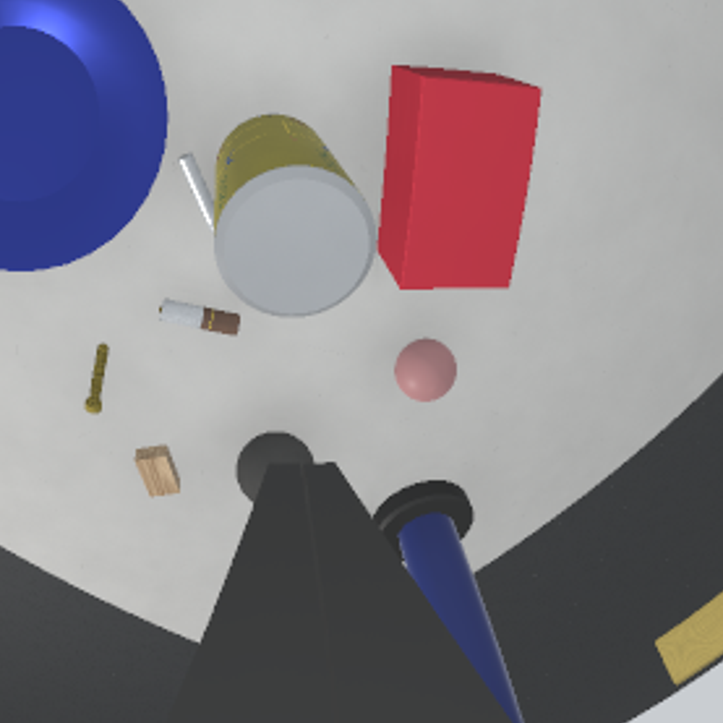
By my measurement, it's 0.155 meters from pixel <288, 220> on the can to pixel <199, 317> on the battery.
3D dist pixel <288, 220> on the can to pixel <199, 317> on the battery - 0.155 meters
